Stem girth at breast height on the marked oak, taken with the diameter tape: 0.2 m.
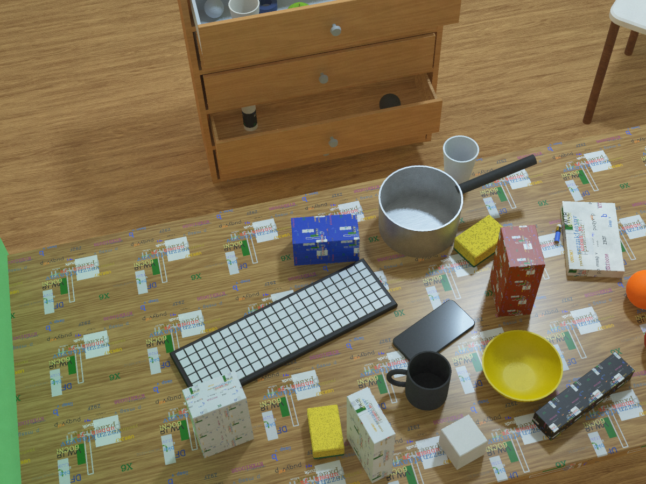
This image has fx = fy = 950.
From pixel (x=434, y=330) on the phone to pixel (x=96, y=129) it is 1.76 m.
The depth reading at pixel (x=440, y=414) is 1.75 m.
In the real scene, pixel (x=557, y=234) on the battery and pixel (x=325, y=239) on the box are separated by 0.49 m, point to point.
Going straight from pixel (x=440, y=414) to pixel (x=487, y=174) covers 0.51 m.
